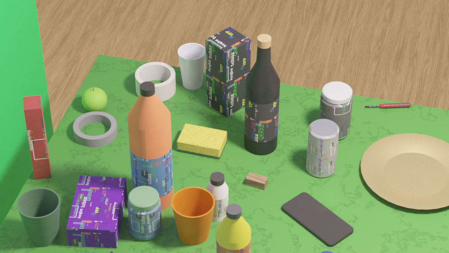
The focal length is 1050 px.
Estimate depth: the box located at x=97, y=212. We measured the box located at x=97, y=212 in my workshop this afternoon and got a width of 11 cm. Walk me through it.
Actual span ~ 11.0 cm (your figure)
Endpoints: (72, 206), (122, 216)
Span in pixels = sqrt((122 - 72)**2 + (216 - 206)**2) = 51 px
Depth = focal length * actual span / span in pixels = 1050 * 11.0 / 51 = 226.5 cm
